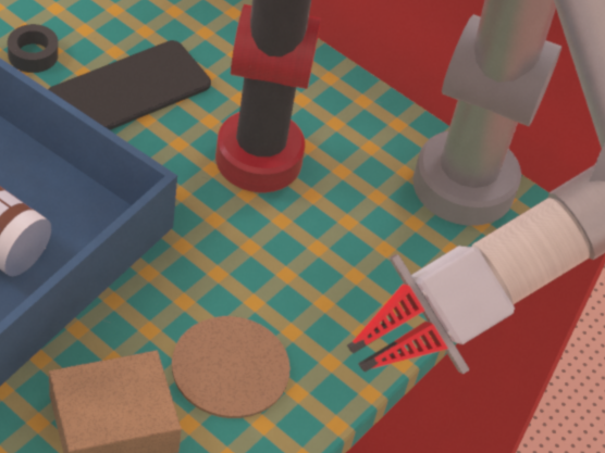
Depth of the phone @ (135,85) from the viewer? 56.6 in.
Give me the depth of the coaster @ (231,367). 49.1 in.
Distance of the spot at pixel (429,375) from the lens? 76.6 in.
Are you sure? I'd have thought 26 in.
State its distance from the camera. 76.6 in.
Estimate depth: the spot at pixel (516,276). 41.1 in.
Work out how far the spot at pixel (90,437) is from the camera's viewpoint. 45.2 in.
